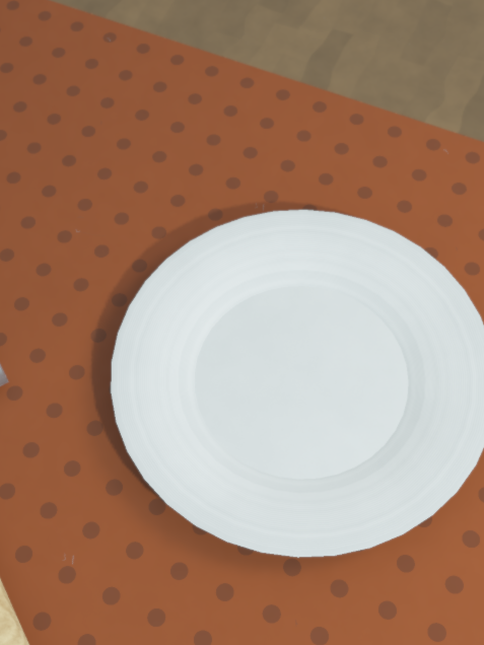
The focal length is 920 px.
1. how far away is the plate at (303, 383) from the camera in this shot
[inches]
It's about 18.5 inches away.
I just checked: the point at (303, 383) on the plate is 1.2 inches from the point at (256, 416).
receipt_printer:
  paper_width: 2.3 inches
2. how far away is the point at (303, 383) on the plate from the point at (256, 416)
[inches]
1.2 inches
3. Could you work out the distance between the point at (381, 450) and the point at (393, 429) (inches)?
0.5 inches
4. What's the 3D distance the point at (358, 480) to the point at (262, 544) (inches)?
2.3 inches
